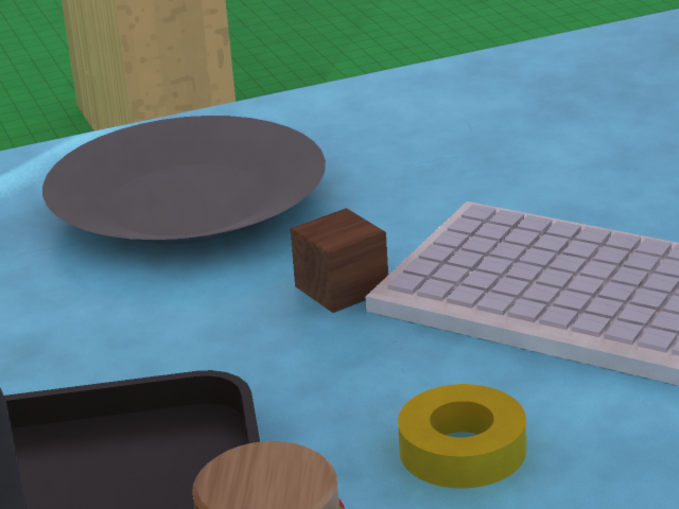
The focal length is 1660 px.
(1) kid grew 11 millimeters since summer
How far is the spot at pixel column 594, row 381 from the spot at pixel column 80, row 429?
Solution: 273 millimeters
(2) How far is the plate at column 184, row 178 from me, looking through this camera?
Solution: 1127 millimeters
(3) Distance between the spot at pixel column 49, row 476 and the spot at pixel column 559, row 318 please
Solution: 287 millimeters
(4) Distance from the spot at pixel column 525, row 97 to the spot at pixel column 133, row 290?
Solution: 368 millimeters
